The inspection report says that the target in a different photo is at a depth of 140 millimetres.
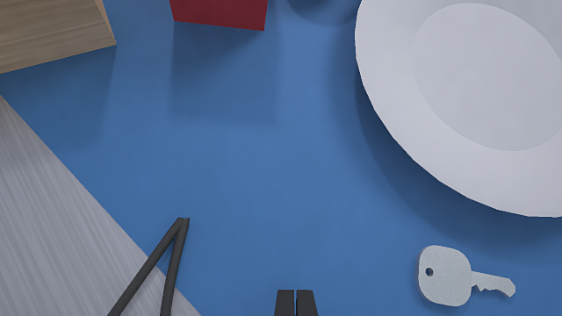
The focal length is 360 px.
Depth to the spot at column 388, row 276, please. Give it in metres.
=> Along the camera's viewing axis, the spot at column 388, row 276 is 0.17 metres out.
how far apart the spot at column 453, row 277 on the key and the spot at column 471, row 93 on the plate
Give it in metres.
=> Measured in 3D, the distance from the spot at column 453, row 277 on the key to the spot at column 471, row 93 on the plate is 0.104 metres.
